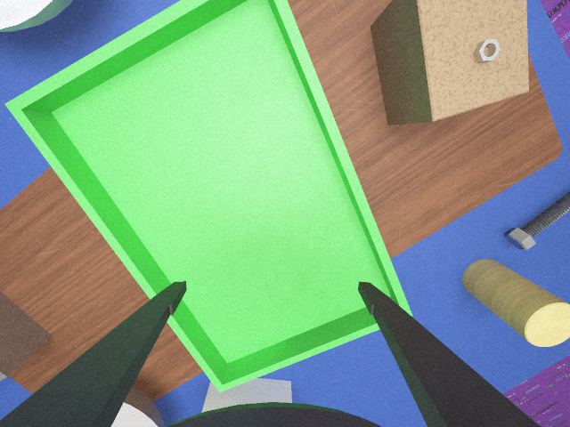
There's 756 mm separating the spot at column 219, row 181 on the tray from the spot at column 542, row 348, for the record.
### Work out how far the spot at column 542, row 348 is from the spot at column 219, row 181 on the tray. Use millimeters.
756 mm

